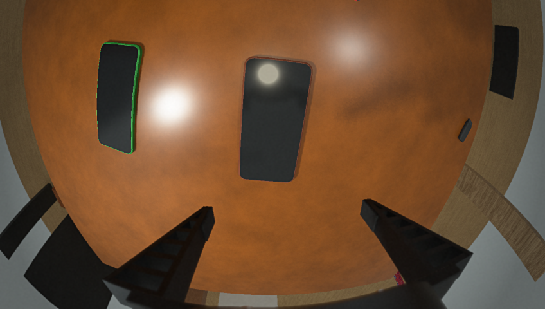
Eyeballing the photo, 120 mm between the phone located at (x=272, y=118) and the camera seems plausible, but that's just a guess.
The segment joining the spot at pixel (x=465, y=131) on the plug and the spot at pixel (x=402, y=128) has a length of 156 mm.
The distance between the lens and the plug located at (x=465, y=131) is 226 mm.
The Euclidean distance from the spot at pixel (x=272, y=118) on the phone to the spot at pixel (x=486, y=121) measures 2413 mm.
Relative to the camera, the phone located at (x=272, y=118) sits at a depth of 217 mm.
